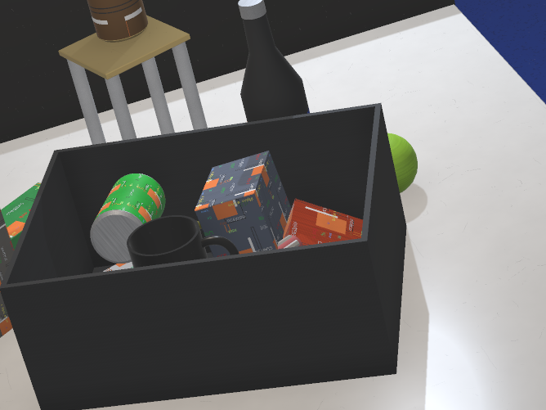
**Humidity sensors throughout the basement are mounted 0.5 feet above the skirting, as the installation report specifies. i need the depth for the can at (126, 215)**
Approx. 6.9 feet

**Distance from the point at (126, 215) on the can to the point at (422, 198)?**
Approx. 1.3 feet

